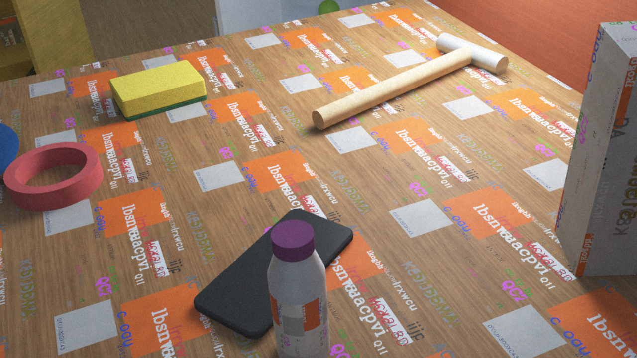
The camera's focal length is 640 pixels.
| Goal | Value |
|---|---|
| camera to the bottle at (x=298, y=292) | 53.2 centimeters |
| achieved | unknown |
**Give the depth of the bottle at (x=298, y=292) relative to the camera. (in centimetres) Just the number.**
44.7

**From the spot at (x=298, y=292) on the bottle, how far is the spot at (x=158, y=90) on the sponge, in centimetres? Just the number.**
46.2

